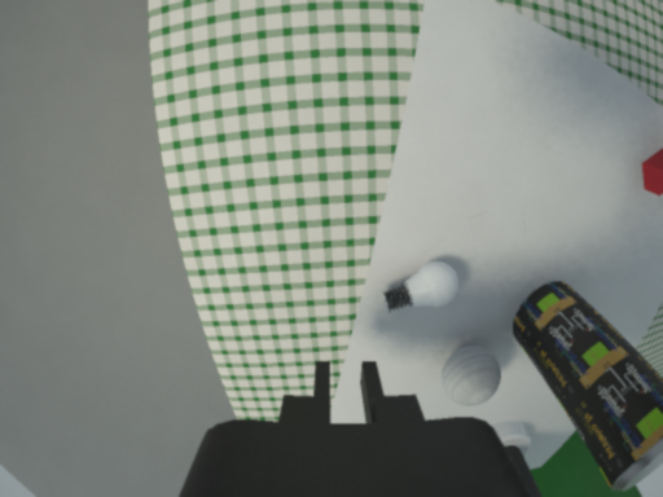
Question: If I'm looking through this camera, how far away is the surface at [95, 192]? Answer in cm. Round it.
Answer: It's roughly 83 centimetres from the lens.

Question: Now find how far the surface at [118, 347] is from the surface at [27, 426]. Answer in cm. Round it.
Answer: It's about 168 centimetres.

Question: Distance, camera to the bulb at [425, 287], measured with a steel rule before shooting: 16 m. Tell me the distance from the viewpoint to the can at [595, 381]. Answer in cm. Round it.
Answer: Close to 12 centimetres.

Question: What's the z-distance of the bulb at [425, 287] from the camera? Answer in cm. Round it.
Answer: About 16 centimetres, going by the photo. Is 16 m a typo?

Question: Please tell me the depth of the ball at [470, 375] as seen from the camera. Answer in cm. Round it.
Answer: It's about 17 centimetres away.

